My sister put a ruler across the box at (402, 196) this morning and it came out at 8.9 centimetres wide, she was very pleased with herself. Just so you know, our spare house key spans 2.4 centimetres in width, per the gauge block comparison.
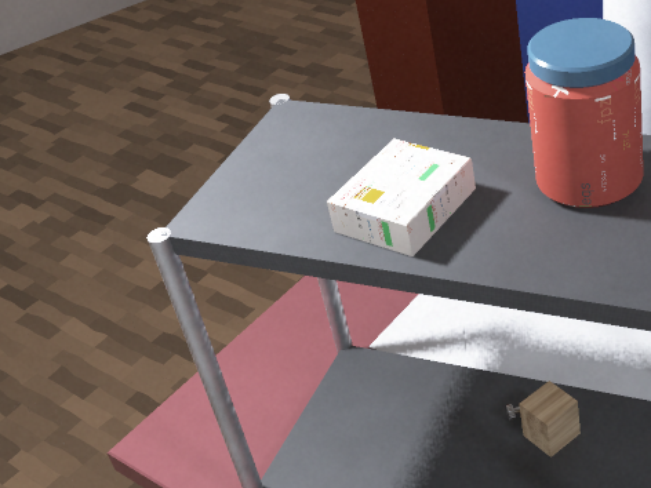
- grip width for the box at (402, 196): 8.9 centimetres
